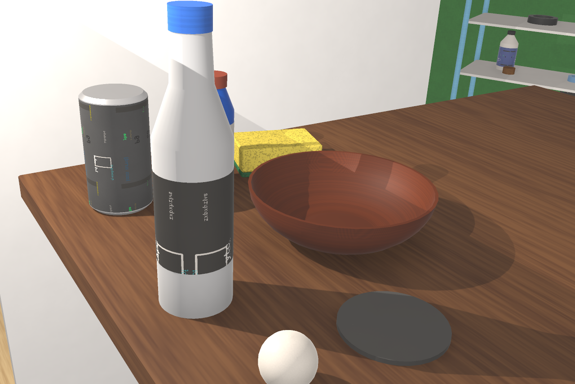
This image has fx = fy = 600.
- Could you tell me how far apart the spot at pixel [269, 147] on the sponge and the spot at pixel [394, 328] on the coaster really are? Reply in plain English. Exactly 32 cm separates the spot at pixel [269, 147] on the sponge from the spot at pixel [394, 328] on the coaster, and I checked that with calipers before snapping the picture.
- The Euclidean distance from the spot at pixel [269, 147] on the sponge to the spot at pixel [394, 328] on the coaster measures 32 cm.
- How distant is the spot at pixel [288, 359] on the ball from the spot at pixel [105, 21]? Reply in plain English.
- Measured point to point, the spot at pixel [288, 359] on the ball and the spot at pixel [105, 21] are 76.3 cm apart.
